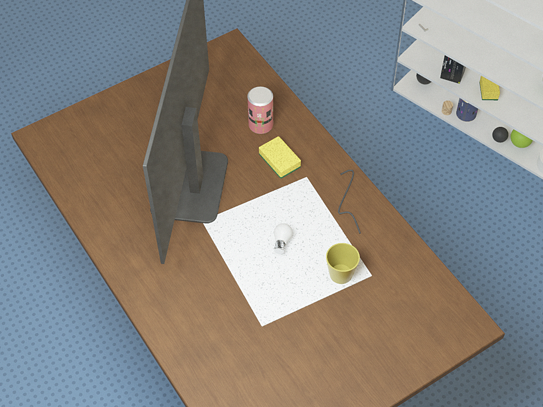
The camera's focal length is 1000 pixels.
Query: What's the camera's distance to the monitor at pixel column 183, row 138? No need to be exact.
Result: Approx. 8 ft
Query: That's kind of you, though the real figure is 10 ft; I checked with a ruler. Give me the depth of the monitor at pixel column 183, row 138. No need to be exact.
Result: 10 ft
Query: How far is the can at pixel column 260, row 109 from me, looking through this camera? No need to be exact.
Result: Approx. 11 ft
